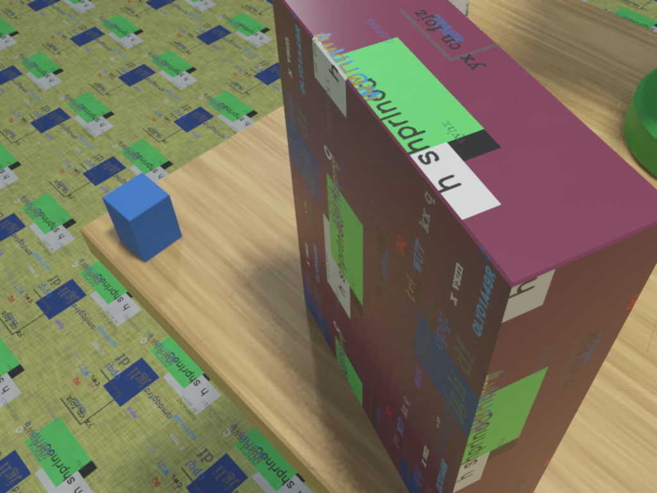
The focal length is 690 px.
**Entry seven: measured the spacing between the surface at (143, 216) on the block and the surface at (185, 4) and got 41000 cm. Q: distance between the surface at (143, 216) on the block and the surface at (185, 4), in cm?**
I think there's been a mix-up: it looks like 203.7 cm, not 41000 cm.

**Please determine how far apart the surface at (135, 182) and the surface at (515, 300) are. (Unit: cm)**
33.6 cm.

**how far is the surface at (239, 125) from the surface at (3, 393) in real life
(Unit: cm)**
90.4 cm.

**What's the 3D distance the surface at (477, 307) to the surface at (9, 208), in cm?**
173.9 cm.

